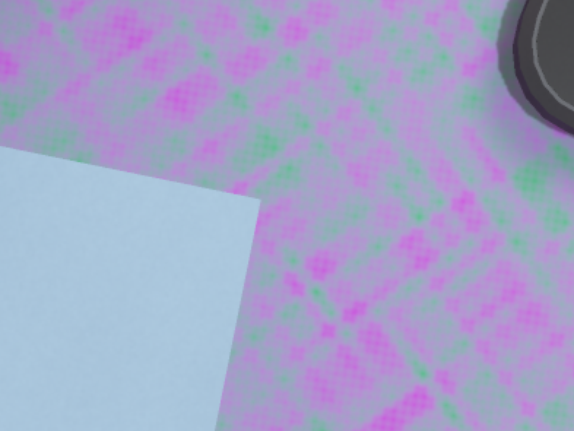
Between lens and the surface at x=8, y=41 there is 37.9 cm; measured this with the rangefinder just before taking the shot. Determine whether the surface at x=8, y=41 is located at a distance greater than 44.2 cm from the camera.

No.

